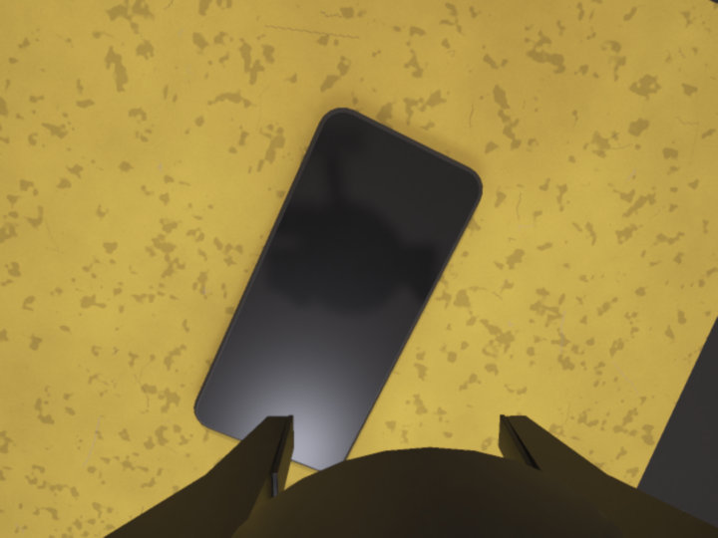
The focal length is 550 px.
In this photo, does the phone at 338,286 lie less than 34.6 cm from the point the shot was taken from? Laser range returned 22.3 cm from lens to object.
yep

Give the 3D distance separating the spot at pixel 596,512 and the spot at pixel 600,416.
19.4 cm

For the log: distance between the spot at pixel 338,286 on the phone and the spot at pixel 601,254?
11.3 cm

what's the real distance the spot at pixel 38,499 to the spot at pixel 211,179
16.6 cm

